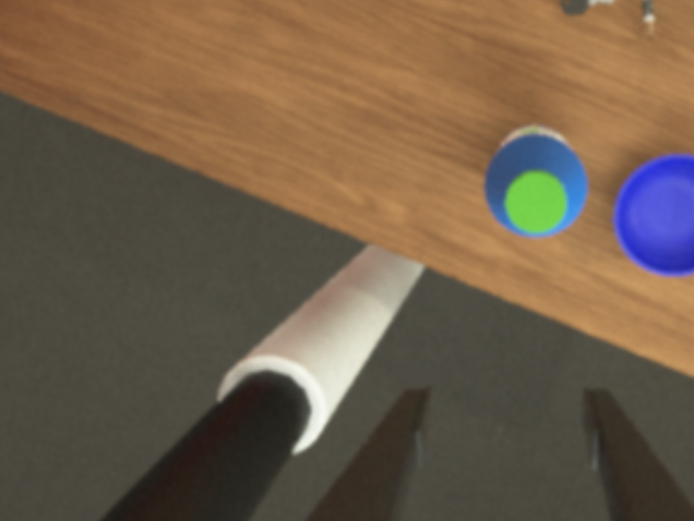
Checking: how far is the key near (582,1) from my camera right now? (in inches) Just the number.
14.2
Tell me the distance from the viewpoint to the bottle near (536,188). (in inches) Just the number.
10
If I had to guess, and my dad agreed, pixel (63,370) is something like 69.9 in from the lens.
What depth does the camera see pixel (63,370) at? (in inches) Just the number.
72.7
